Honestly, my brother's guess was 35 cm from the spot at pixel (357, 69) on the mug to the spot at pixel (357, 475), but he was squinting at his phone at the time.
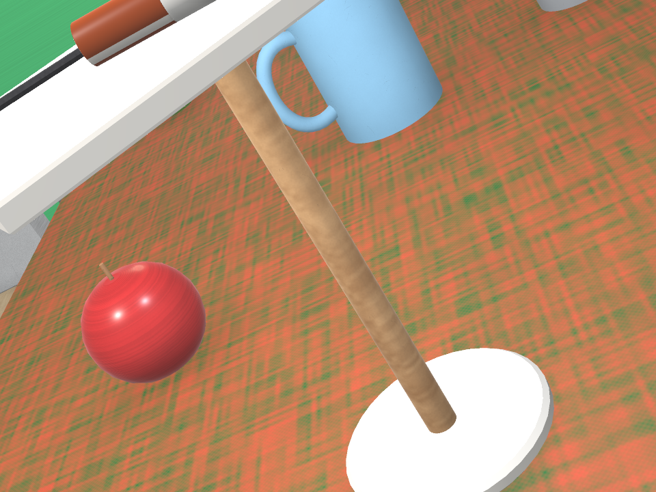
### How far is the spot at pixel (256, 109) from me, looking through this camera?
31 cm

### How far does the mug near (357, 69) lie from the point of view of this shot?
62.8 cm

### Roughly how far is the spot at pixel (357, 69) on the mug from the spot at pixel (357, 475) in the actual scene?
32.1 cm

